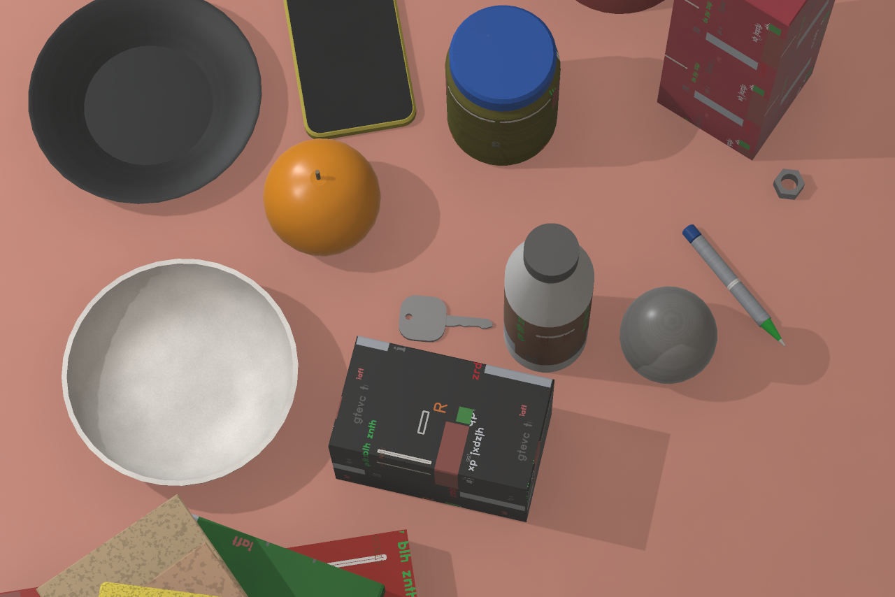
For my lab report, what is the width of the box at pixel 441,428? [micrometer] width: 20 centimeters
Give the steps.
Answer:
Actual size = 20.0 cm (as stated)
So the width is 20.0 cm.
